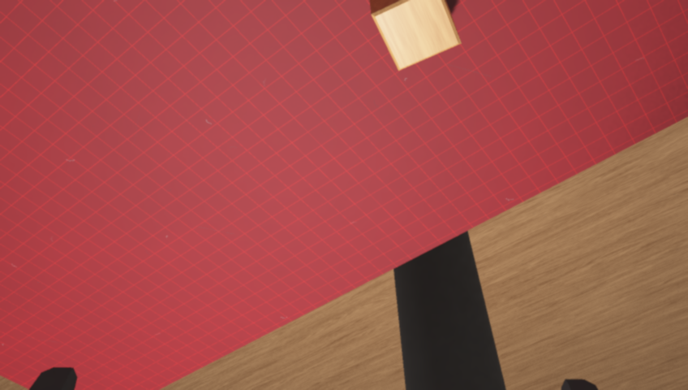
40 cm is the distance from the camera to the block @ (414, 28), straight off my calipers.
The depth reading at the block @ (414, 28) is 40 cm.
